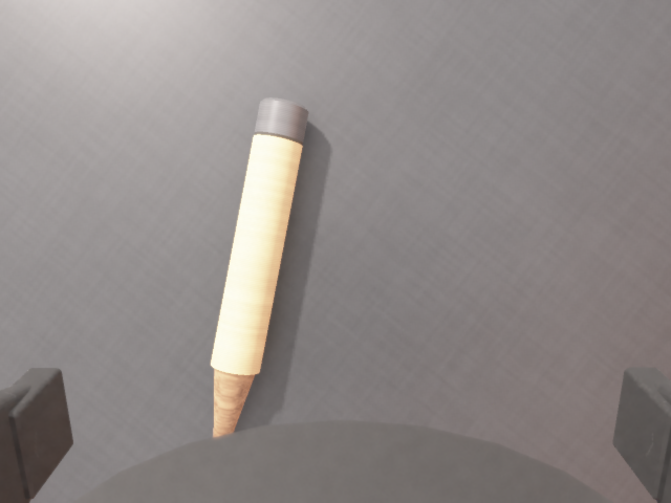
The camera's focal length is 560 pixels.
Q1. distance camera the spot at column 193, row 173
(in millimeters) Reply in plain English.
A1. The camera is separated from the spot at column 193, row 173 by 185 millimetres.

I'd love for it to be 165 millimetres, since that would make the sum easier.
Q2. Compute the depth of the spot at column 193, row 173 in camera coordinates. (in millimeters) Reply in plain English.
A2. Measured from the camera, the spot at column 193, row 173 is 185 millimetres away.

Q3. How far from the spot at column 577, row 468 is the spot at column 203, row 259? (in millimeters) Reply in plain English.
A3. Measured point to point, the spot at column 203, row 259 and the spot at column 577, row 468 are 141 millimetres apart.

